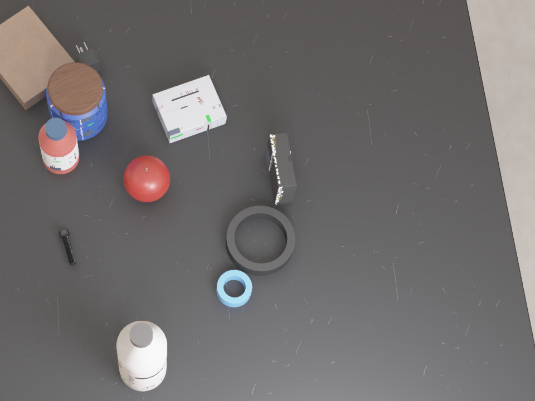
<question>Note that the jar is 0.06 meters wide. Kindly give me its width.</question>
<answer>0.06 meters</answer>
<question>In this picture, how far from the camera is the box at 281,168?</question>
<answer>1.42 meters</answer>
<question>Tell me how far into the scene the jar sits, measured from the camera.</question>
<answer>1.42 meters</answer>
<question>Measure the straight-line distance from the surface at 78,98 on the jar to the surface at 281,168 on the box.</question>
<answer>0.22 meters</answer>
